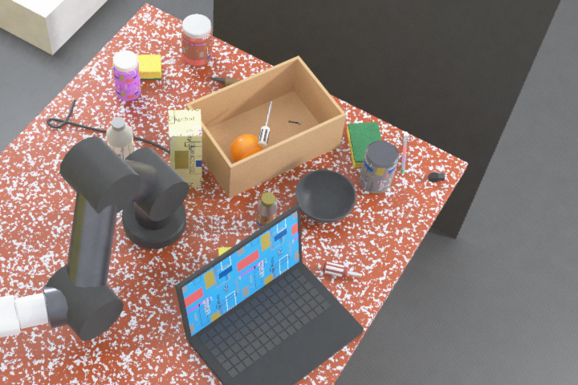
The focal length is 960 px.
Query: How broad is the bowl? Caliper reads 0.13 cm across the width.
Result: That 0.13 cm doesn't fit this picture. I'd estimate 0.13 m.
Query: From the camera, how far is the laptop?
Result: 1.99 m
